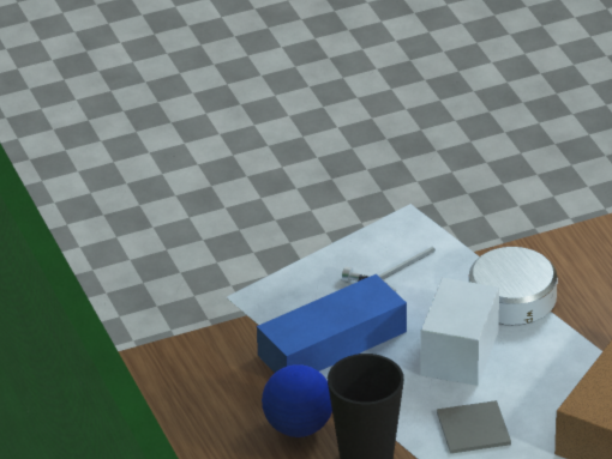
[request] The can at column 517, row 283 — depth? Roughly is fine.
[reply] 3.2 meters.
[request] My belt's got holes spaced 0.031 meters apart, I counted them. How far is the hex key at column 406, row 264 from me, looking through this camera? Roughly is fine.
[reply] 3.3 meters.
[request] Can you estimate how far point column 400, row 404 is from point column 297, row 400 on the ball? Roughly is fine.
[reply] 0.1 meters.
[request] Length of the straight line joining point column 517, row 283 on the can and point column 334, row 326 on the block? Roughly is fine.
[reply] 0.2 meters.
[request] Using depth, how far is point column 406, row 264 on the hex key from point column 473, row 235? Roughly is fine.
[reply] 1 meter.
